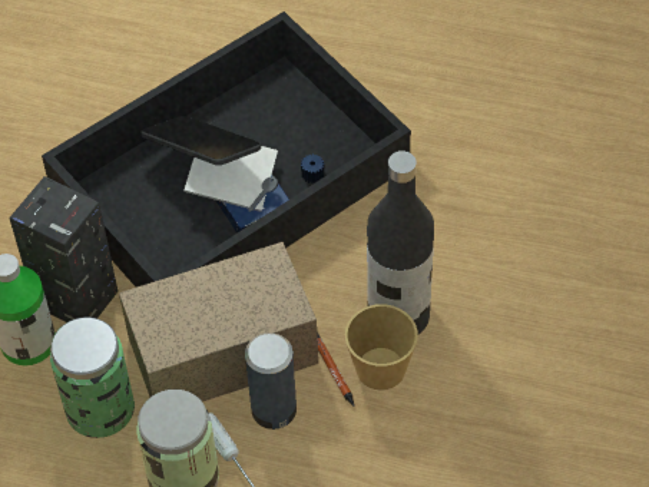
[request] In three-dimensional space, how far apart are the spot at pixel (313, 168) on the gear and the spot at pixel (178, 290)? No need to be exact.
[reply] ~0.3 metres
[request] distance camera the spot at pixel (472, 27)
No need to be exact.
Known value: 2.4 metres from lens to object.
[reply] 2.4 metres
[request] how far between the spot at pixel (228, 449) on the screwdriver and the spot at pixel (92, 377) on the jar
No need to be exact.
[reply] ~0.2 metres
